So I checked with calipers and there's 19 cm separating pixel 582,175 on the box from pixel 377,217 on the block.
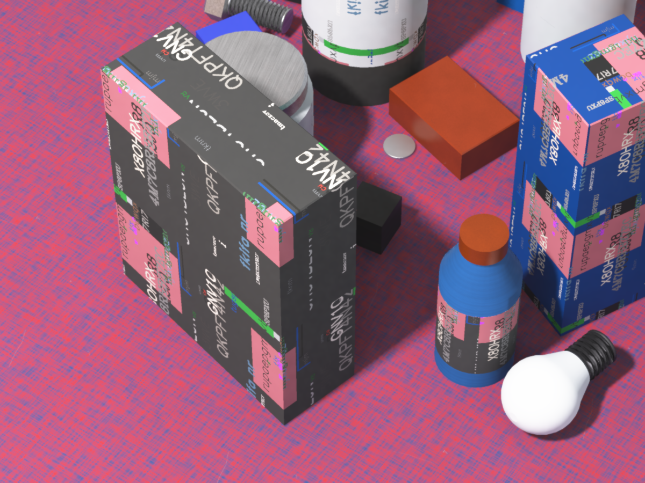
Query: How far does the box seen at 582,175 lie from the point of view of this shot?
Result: 131 cm
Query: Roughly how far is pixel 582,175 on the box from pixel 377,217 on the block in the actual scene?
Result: 19 cm
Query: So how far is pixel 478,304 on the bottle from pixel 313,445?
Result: 14 cm
